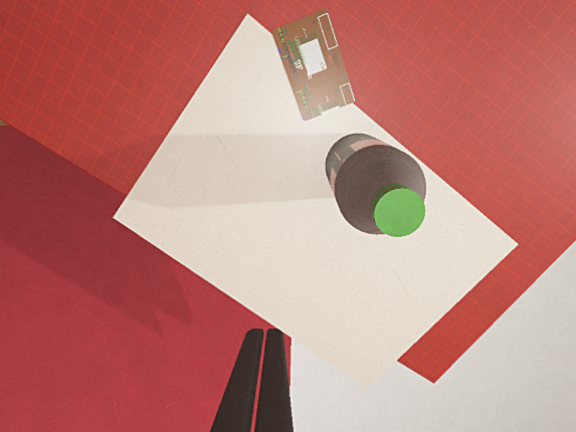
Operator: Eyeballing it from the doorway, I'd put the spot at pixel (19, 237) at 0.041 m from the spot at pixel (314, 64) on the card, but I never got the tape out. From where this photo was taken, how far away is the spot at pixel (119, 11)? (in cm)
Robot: 34.7
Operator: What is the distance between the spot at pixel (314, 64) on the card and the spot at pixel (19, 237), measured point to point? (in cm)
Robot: 71.4
